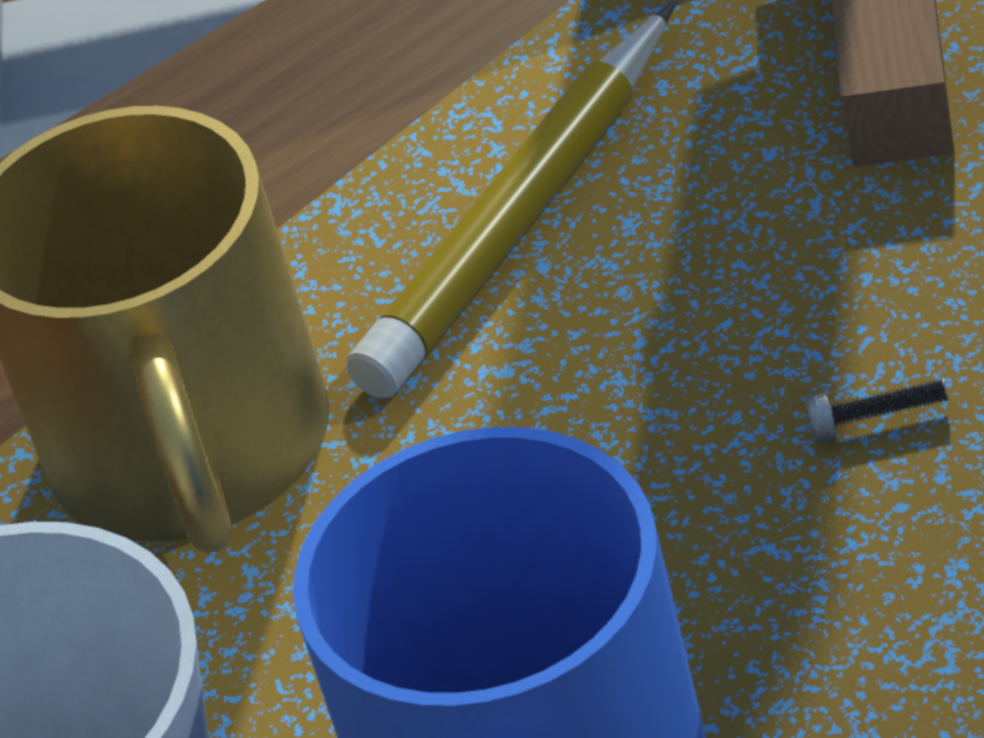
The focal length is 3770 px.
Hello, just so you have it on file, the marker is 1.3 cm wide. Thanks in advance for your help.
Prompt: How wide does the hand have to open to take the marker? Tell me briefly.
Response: You said it's 1.3 cm.

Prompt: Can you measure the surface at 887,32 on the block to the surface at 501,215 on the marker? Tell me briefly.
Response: I get 9.8 cm.

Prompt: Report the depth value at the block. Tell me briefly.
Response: That's 85.9 cm.

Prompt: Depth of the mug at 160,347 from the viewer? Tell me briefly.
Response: The camera is 76.8 cm from the mug at 160,347.

